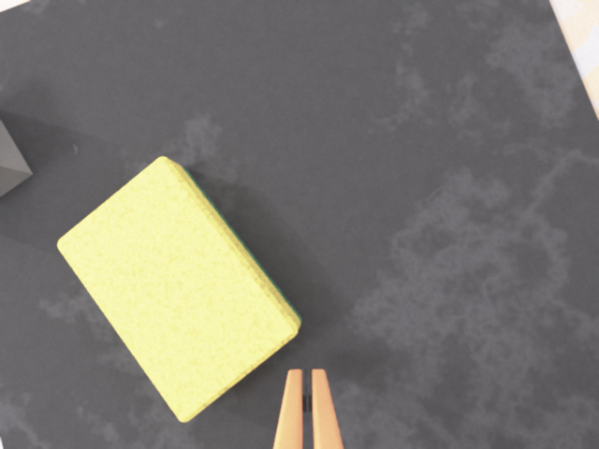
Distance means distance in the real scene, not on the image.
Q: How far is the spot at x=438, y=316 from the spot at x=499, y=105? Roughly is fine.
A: 10 centimetres
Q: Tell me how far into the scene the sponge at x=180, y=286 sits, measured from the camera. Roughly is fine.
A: 16 centimetres
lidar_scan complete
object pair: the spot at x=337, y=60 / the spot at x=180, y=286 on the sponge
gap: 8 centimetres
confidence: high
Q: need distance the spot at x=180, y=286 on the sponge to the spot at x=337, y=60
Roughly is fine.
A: 8 centimetres
